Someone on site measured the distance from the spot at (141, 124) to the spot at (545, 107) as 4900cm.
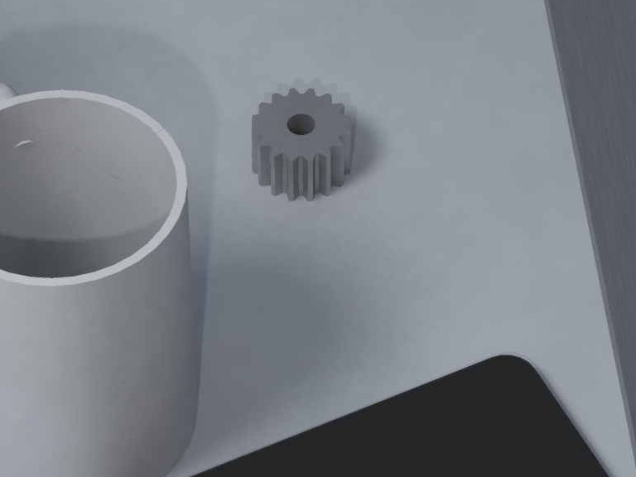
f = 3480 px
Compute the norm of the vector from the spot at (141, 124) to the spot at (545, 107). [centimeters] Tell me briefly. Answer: Roughly 20cm. The 4900cm figure must have the wrong number or unit.
